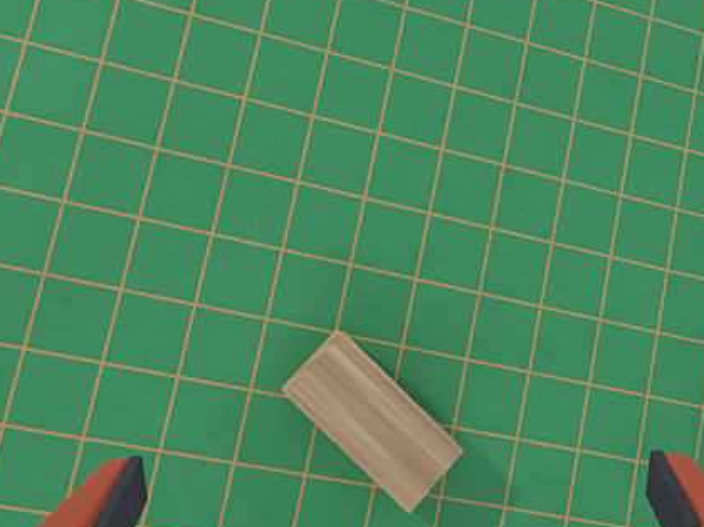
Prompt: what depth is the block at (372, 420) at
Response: 18.8 cm

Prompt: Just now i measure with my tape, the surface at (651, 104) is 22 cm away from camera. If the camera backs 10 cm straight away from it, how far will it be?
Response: 32 cm

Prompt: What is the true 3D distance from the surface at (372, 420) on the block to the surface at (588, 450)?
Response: 6.6 cm

